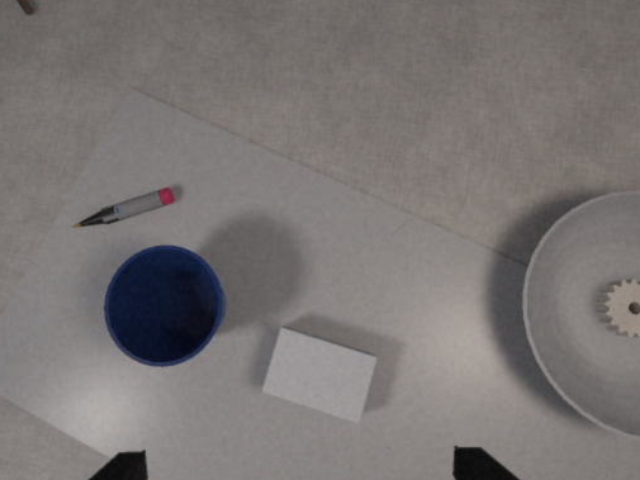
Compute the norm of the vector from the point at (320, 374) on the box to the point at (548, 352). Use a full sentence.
The 3D distance between the point at (320, 374) on the box and the point at (548, 352) comes to 172 millimeters.
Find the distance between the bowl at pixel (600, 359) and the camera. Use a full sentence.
The z-distance from the camera to the bowl at pixel (600, 359) is 375 millimeters.
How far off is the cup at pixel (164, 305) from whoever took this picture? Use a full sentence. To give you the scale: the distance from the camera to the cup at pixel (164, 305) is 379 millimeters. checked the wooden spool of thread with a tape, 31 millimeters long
The distance between the lens and the cup at pixel (164, 305) is 379 millimeters.
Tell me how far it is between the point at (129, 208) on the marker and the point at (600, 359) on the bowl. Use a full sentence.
As the crow flies, the point at (129, 208) on the marker to the point at (600, 359) on the bowl is 397 millimeters.
